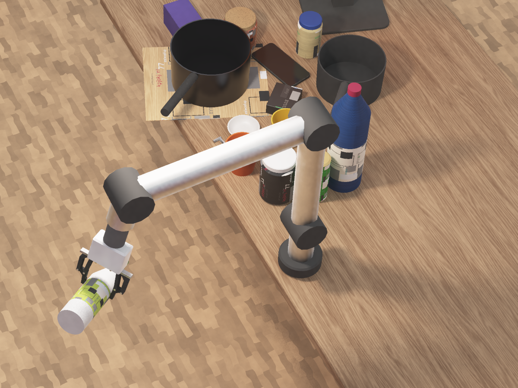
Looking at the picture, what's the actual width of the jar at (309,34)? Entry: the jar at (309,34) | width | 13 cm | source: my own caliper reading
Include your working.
Physical size ~ 13.0 cm (your figure)
No estimate is needed, so the answer is 13.0 cm.
